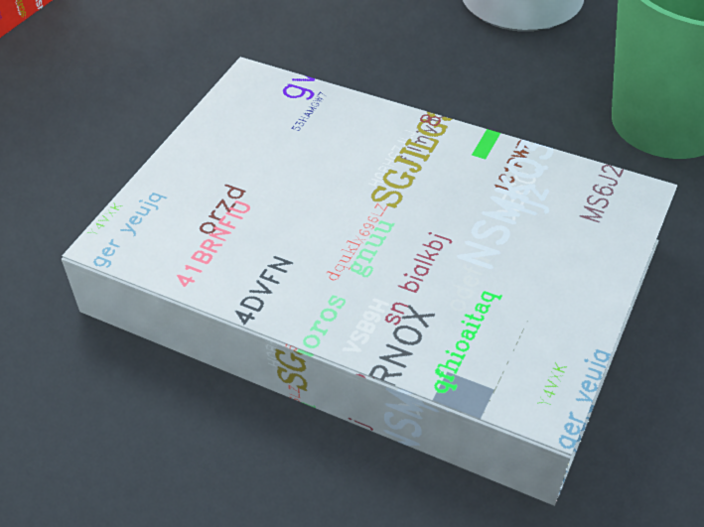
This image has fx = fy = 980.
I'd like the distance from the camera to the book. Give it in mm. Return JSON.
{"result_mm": 384}
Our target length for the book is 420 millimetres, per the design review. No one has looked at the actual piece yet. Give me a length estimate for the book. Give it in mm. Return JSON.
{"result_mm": 211}
